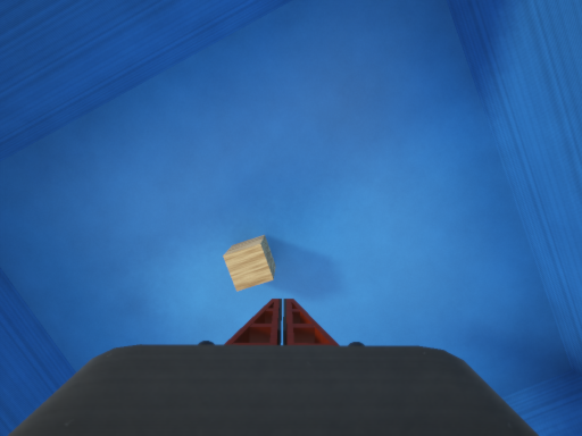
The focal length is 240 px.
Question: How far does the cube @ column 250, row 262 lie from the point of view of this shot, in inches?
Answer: Around 5.2 inches

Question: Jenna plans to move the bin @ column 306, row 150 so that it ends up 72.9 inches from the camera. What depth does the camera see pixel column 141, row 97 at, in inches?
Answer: Around 5.5 inches

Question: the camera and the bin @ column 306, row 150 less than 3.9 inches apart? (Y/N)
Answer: N

